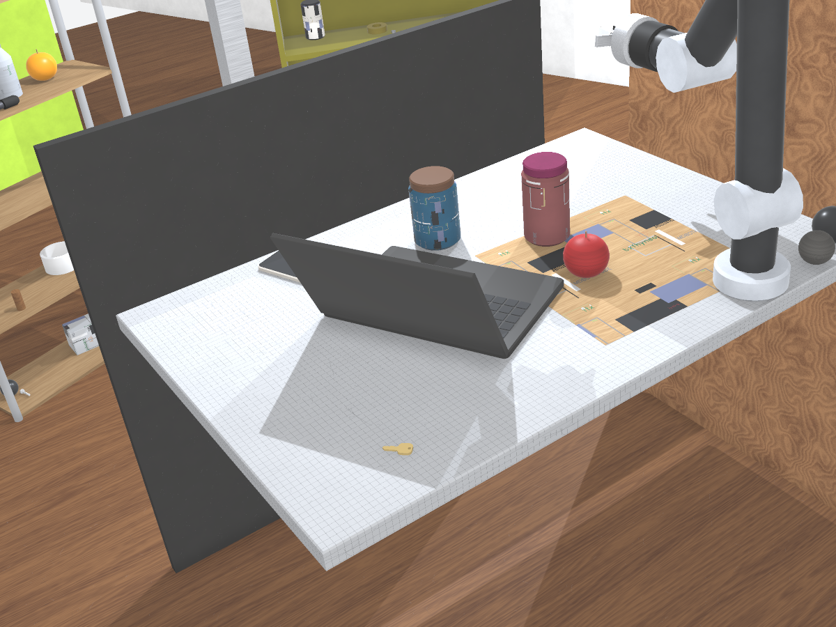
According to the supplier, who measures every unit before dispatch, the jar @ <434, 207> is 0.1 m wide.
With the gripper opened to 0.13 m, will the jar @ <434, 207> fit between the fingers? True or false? True
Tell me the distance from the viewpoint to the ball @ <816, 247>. ~1.98 m
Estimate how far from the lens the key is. ~1.67 m
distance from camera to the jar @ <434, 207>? ~2.15 m
